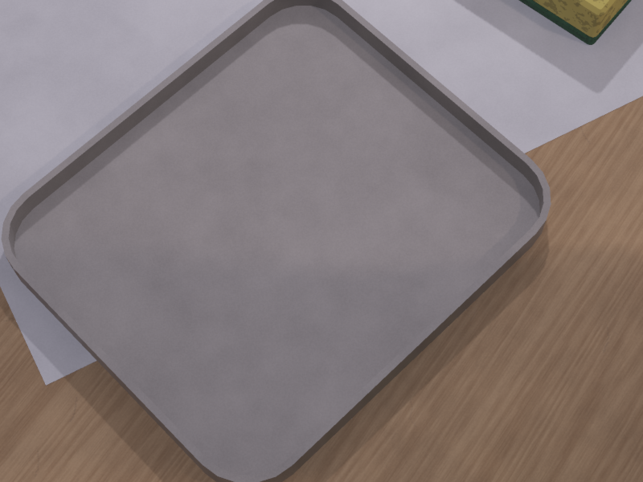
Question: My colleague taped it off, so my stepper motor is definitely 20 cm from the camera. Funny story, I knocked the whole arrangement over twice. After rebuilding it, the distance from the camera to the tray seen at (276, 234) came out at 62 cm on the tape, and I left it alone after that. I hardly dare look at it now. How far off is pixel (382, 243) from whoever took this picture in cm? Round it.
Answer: 62

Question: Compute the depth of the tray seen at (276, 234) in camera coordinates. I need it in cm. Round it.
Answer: 62

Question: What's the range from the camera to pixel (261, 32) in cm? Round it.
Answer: 67

